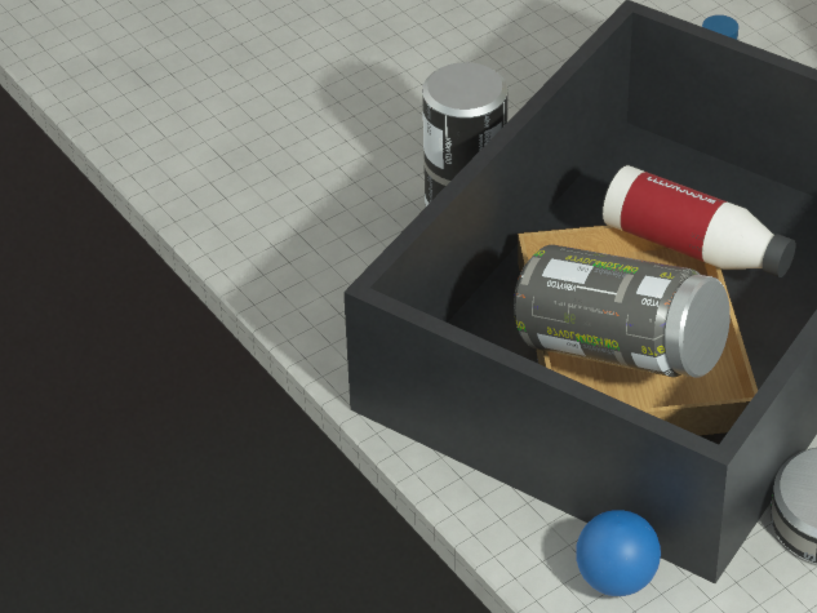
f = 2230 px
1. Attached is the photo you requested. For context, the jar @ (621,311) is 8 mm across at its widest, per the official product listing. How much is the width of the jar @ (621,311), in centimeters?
8 mm can't be right. It looks like about 8 cm.
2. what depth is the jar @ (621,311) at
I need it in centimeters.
154 cm
